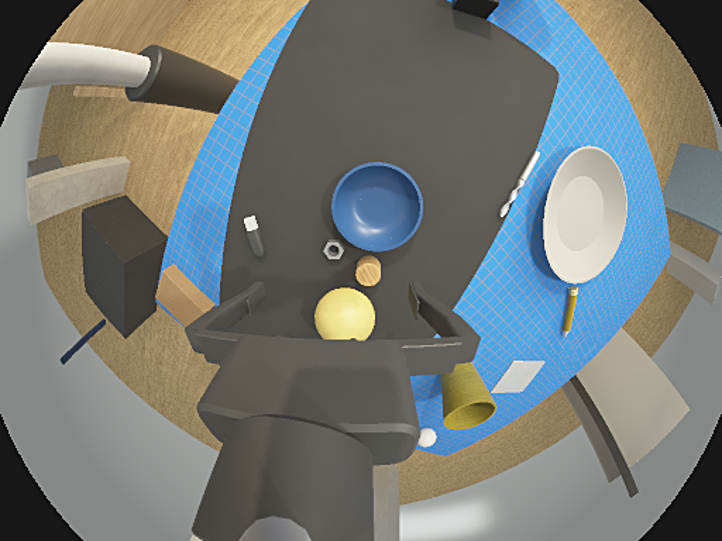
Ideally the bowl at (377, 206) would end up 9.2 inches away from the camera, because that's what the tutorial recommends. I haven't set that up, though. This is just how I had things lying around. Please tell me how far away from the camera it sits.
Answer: 9.4 inches
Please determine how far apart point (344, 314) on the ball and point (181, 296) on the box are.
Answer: 9.8 inches
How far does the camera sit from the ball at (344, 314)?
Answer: 9.1 inches
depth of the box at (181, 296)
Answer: 11 inches
